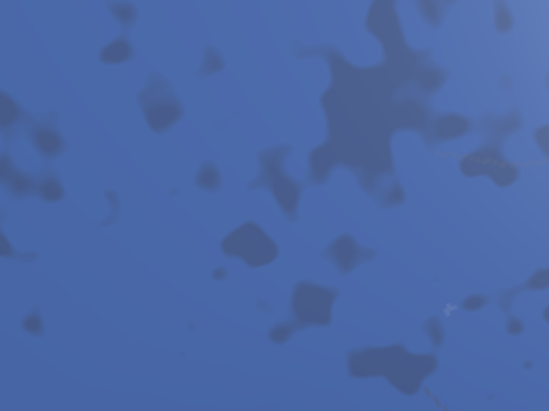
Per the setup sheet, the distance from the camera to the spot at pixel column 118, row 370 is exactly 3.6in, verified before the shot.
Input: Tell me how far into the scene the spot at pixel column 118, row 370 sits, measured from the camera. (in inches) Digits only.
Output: 3.6
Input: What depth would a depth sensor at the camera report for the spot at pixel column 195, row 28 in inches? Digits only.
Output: 3.1
